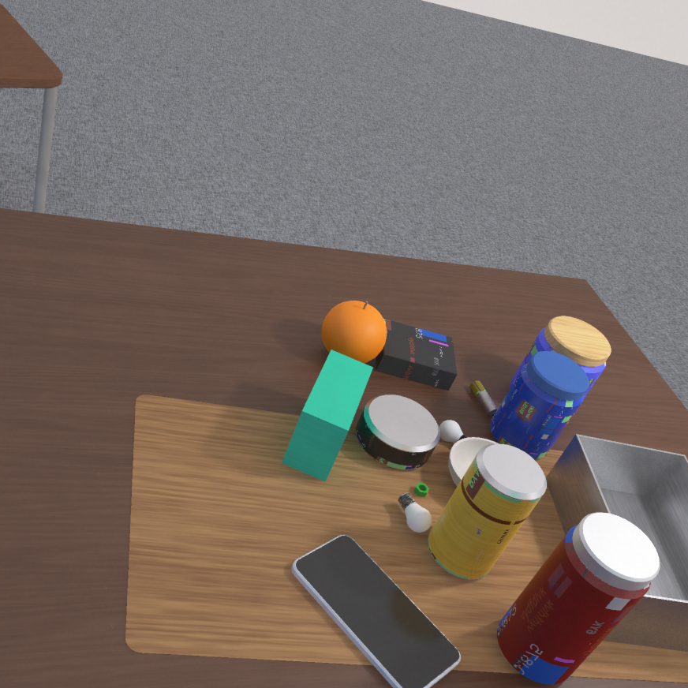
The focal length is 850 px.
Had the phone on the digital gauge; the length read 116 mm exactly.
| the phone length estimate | 116 mm |
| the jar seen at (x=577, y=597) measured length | 122 mm |
